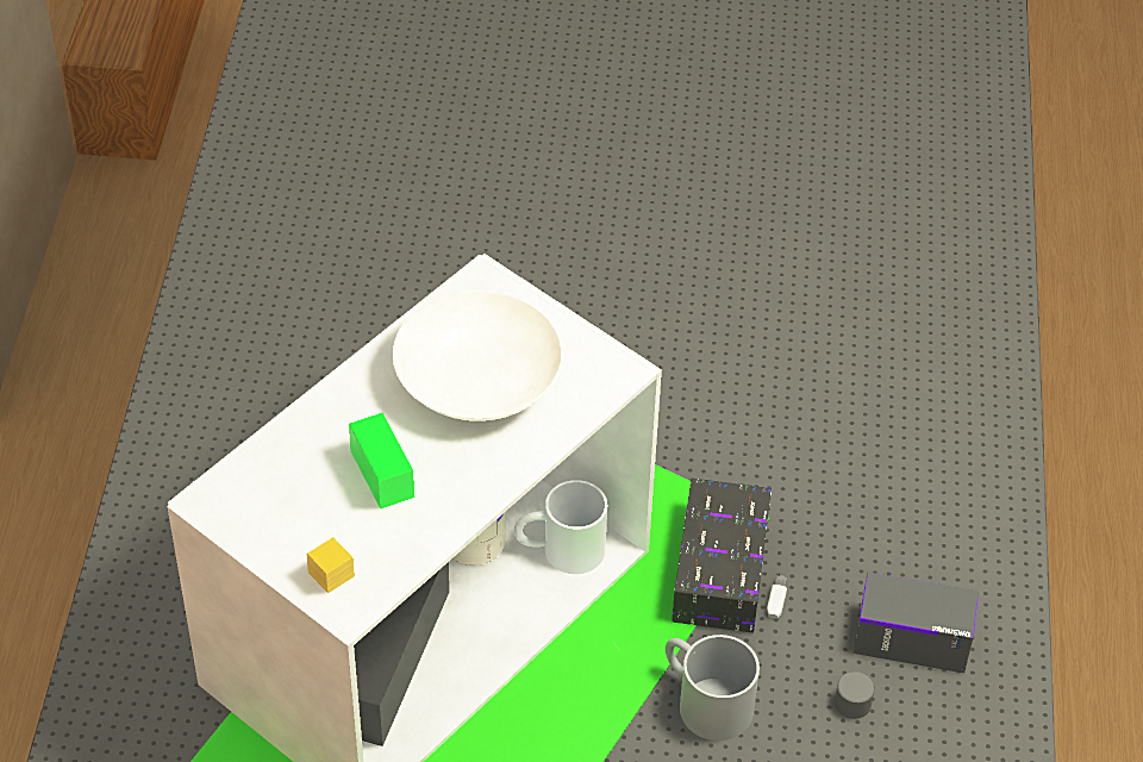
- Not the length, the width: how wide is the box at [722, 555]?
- 0.3 ft
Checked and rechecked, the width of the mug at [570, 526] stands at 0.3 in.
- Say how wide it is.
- Roughly 0.3 ft. The 0.3 in figure must have the wrong number or unit.
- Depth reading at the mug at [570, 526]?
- 9.1 ft
